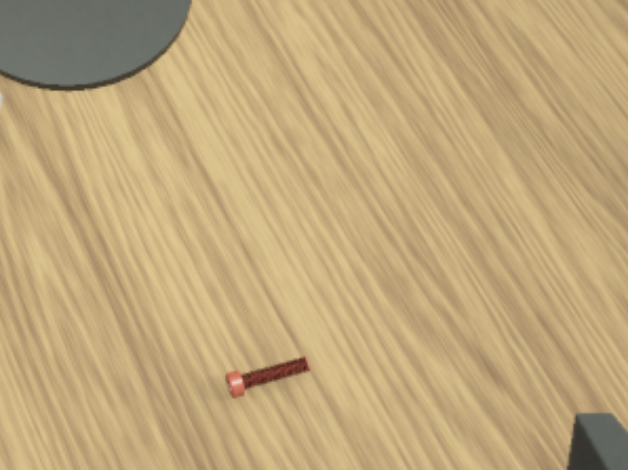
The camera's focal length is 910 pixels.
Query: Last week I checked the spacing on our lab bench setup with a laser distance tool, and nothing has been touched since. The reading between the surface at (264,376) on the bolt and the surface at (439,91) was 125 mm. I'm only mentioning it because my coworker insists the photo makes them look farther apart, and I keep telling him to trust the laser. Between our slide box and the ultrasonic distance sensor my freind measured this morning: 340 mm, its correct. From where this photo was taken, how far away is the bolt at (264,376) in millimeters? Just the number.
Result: 276
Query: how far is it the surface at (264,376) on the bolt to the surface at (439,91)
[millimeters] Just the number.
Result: 125
